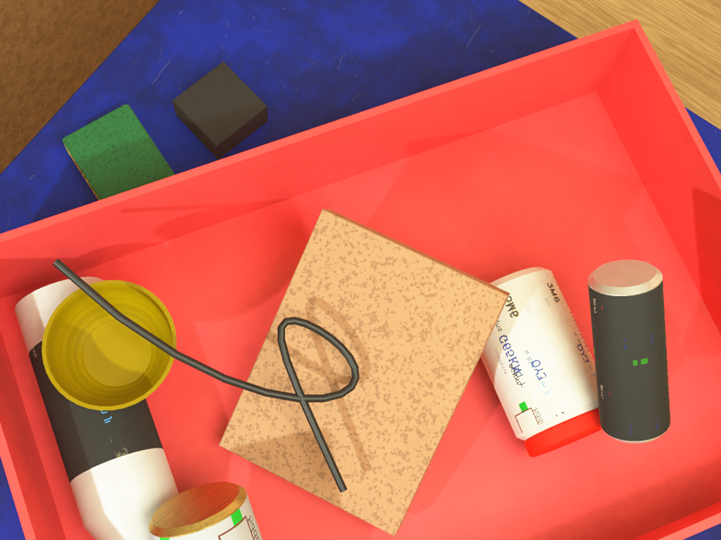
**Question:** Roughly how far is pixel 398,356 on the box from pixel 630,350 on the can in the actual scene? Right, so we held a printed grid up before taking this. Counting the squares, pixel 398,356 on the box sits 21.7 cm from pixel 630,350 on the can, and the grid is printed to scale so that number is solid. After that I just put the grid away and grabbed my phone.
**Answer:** 21.7 cm

